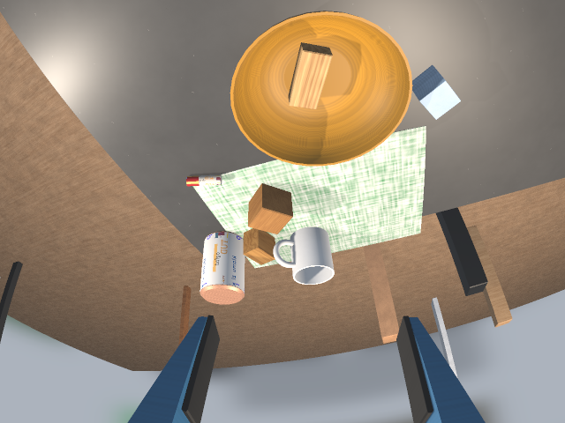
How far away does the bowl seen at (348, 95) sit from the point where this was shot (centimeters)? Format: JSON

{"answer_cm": 36.7}

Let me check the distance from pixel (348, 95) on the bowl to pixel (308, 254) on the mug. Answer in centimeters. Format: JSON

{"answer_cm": 27.2}

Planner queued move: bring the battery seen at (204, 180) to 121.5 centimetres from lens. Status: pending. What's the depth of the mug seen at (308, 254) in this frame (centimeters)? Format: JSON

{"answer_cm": 54.1}

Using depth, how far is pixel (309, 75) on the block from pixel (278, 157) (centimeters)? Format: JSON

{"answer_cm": 10.1}

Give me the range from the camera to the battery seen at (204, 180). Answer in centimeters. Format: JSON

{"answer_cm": 45.5}

